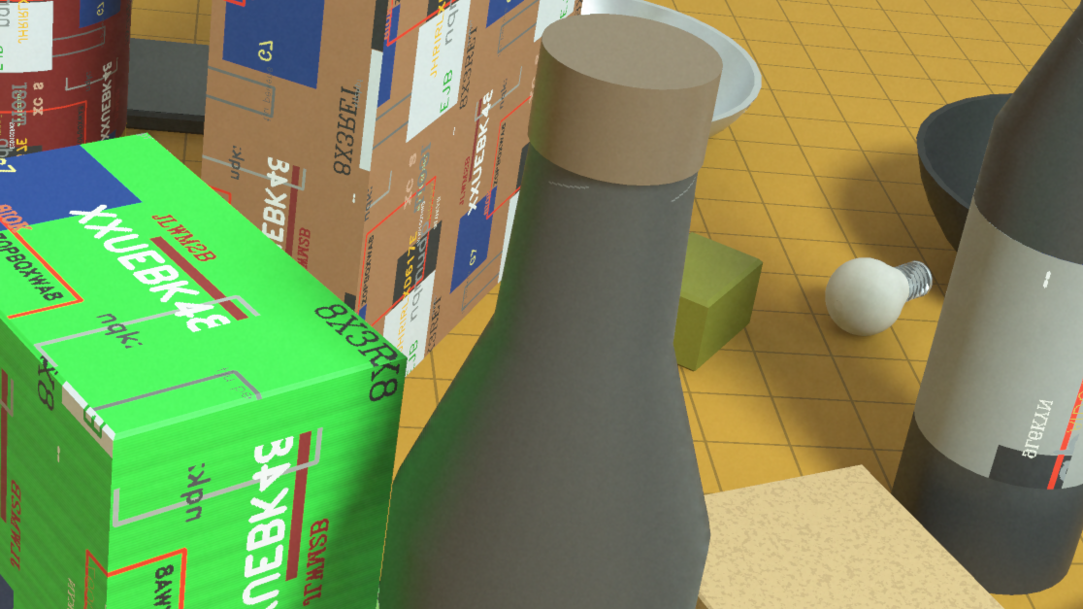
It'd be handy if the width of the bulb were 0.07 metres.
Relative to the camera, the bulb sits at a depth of 0.704 metres.
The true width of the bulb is 0.033 metres.
